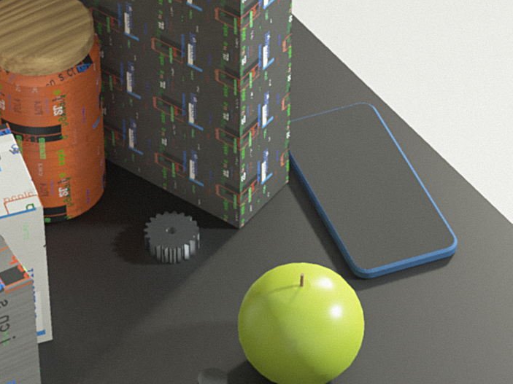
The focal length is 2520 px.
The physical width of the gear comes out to 4 centimeters.
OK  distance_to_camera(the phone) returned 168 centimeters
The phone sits 168 centimeters from the camera.
